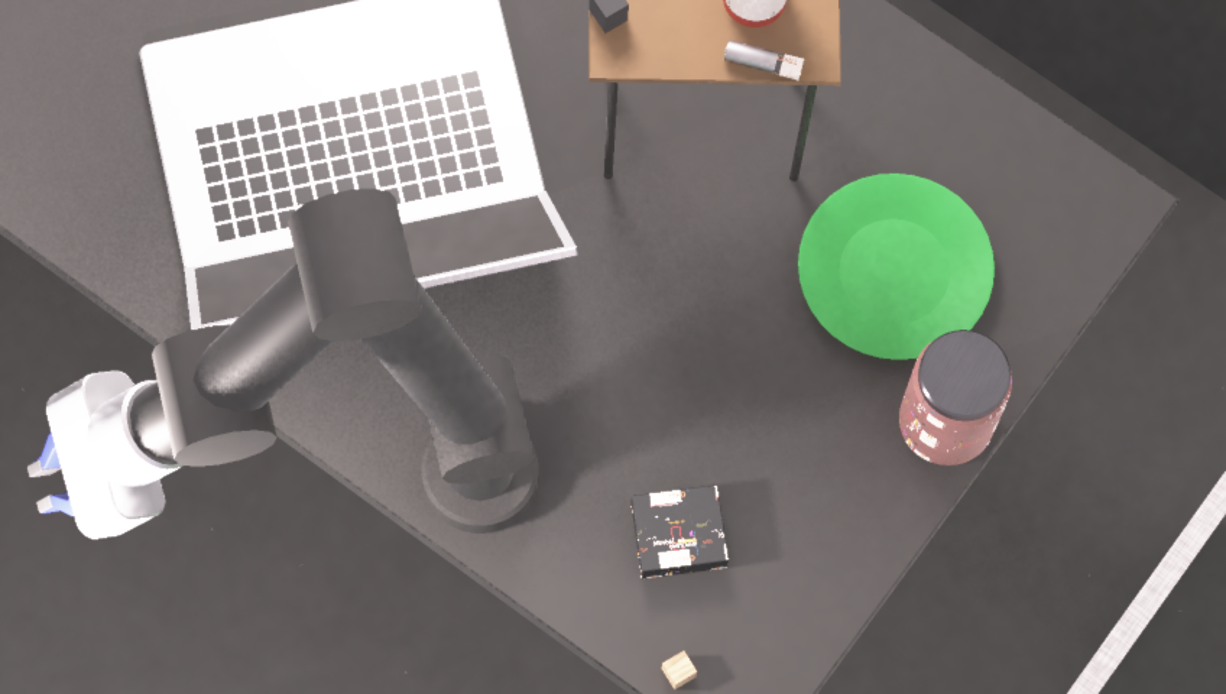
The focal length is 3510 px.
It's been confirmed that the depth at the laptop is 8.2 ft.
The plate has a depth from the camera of 8.2 ft.
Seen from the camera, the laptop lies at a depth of 8.2 ft.
